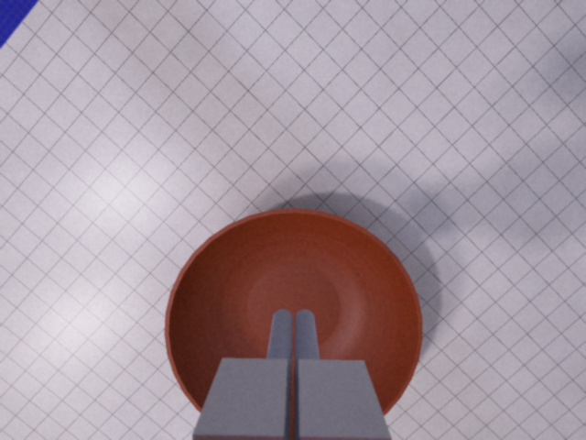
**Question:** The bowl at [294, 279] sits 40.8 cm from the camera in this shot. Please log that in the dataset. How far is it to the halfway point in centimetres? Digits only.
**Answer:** 20.4

